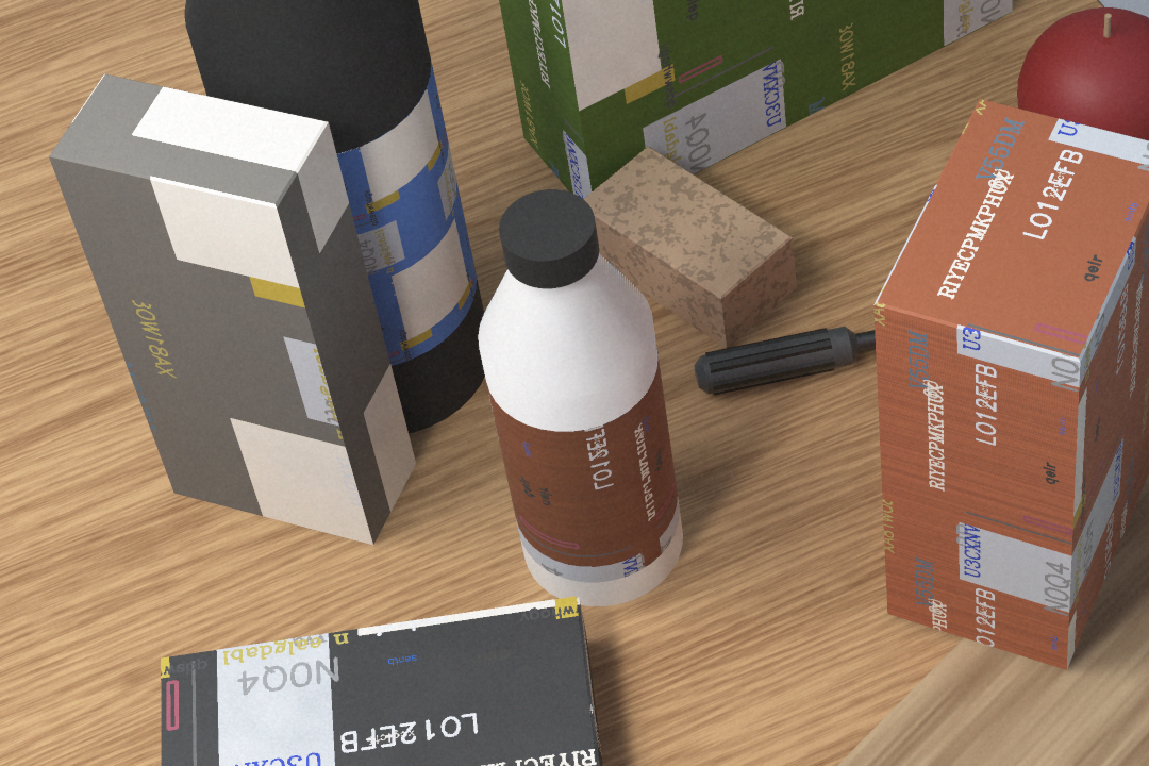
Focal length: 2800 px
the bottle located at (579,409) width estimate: 5.6 cm
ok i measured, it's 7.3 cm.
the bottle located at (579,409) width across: 7.3 cm
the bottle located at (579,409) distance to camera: 116.7 cm
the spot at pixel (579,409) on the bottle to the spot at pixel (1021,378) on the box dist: 19.2 cm
